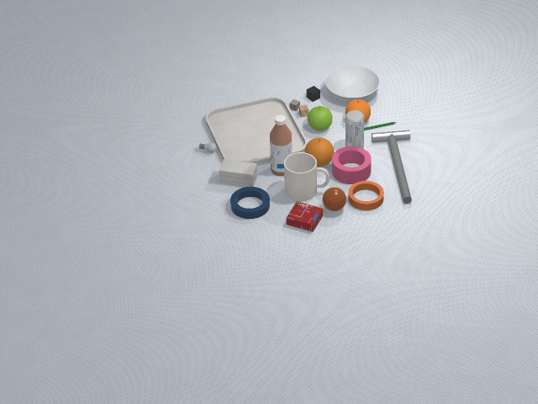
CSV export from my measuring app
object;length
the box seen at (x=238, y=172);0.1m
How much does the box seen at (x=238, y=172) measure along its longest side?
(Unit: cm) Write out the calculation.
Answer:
Actual size: about 10.0 cm (from the question)
There's nothing to calculate: the length is 10.0 cm.
